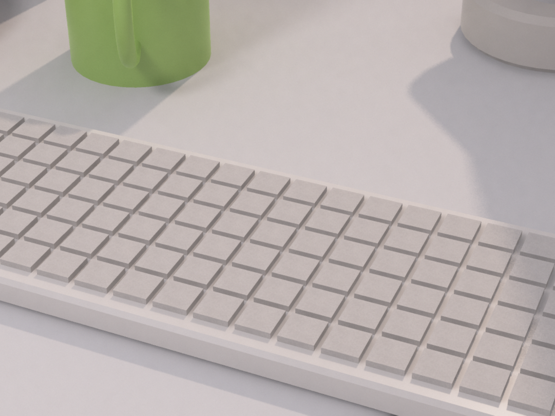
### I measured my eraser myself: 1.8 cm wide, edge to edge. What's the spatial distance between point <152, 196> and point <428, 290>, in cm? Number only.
14.6

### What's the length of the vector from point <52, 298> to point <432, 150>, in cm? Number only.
22.7

